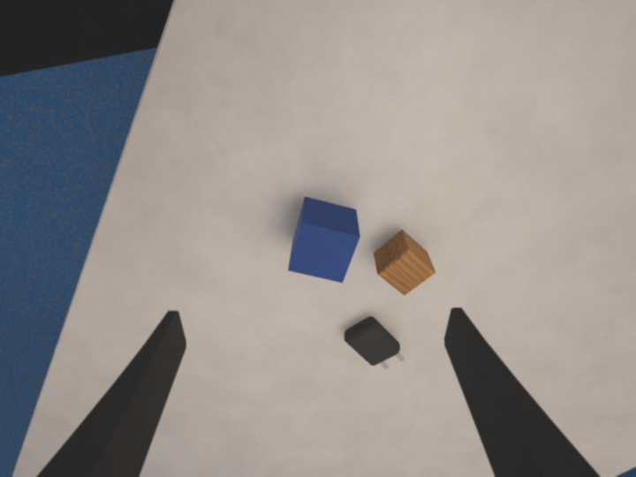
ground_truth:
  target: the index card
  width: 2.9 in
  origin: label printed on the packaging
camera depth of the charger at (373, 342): 13.7 in
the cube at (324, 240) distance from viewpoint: 10.3 in
